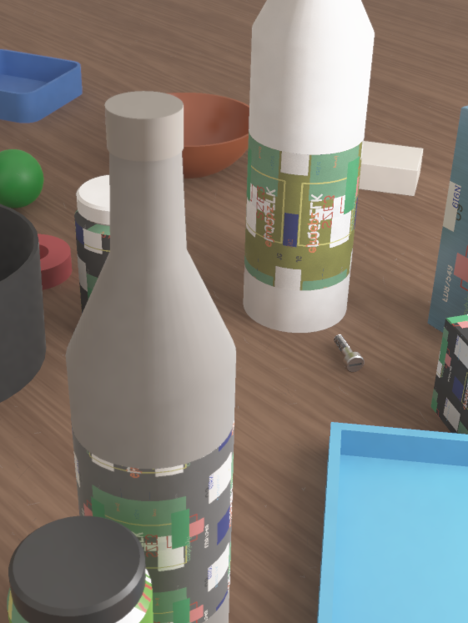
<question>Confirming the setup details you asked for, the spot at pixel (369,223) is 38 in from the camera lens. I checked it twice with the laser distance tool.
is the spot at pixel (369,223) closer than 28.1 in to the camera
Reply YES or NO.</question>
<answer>NO.</answer>
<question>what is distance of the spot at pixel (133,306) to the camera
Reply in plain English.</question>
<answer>It's 15.8 in away.</answer>
